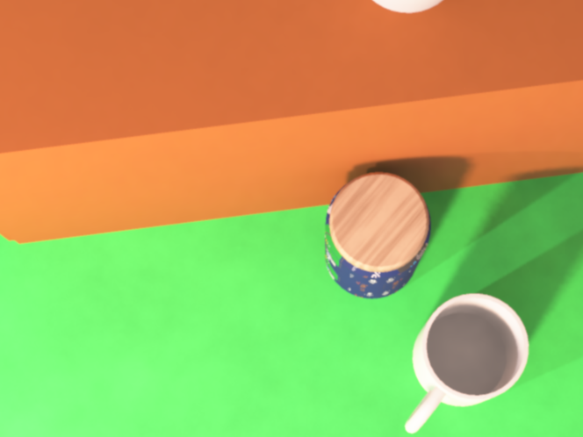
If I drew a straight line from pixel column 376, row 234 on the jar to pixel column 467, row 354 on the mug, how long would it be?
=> 0.181 m
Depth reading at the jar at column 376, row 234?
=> 0.983 m
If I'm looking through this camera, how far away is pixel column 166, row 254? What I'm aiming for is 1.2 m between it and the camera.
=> 1.138 m
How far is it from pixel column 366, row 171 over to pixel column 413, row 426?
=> 0.188 m
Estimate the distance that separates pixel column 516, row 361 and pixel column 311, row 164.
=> 0.218 m
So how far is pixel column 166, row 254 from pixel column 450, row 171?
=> 0.237 m
